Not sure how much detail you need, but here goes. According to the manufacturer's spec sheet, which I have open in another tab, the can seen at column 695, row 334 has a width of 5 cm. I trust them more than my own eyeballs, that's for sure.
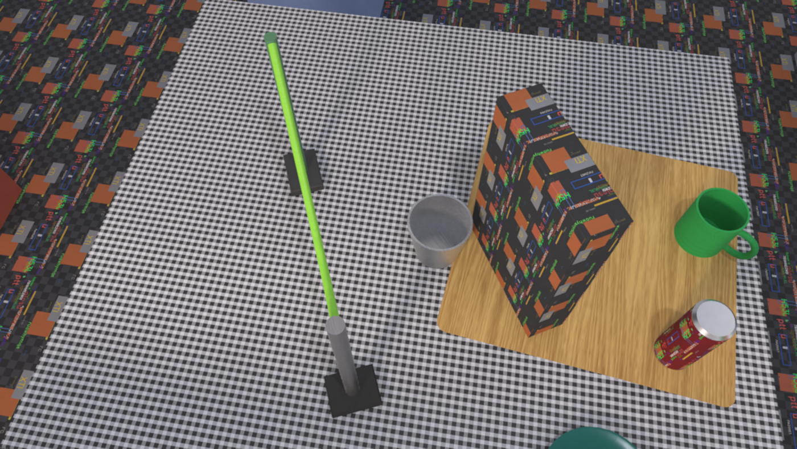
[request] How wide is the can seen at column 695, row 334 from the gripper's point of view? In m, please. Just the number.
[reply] 0.05
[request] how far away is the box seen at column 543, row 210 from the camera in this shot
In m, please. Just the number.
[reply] 0.623
